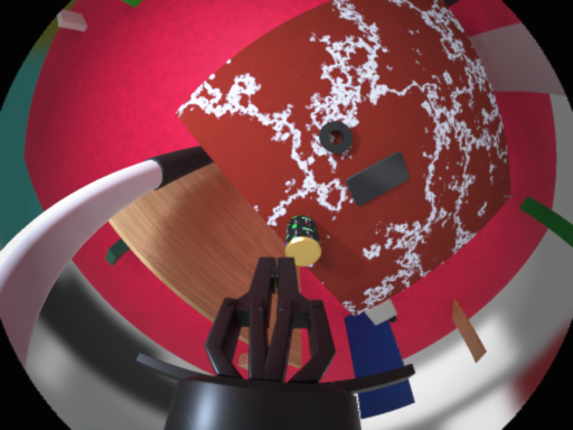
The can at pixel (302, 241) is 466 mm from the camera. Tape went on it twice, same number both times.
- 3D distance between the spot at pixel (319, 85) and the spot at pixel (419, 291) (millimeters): 2929
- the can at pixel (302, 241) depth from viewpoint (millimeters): 466
